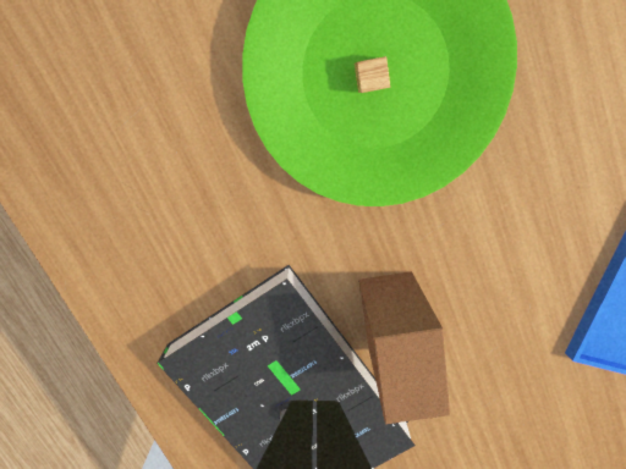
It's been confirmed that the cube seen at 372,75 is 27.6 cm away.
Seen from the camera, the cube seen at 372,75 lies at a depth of 27.6 cm.
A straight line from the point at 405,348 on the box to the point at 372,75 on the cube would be 15.7 cm long.
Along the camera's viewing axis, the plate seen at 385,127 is 30.2 cm out.
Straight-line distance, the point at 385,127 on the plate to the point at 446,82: 4.6 cm.
